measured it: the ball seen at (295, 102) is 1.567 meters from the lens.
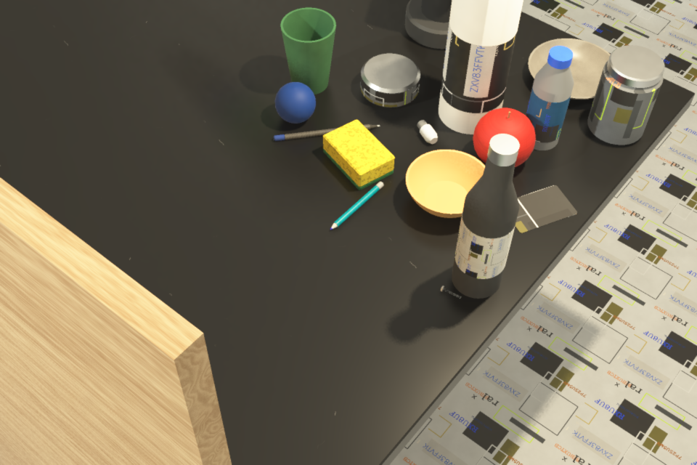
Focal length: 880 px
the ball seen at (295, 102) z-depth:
1.567 meters
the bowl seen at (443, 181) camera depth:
1.53 meters
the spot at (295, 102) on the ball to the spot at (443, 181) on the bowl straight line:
0.298 meters
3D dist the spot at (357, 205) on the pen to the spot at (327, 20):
0.369 meters
